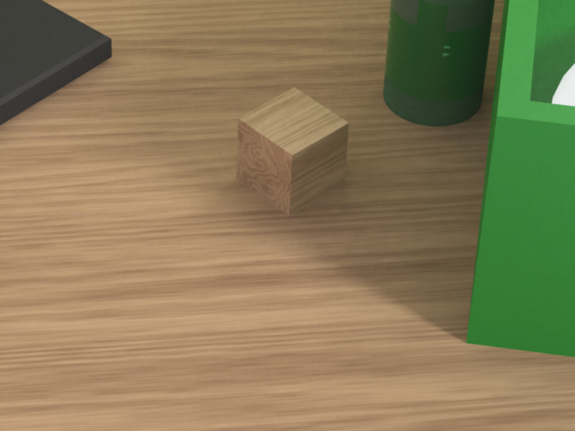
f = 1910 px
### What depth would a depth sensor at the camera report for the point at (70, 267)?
825 millimetres

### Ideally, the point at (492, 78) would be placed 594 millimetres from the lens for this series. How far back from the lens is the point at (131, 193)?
864 millimetres

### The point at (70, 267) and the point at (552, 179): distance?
218 millimetres

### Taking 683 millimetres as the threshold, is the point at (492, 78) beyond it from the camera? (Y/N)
Y

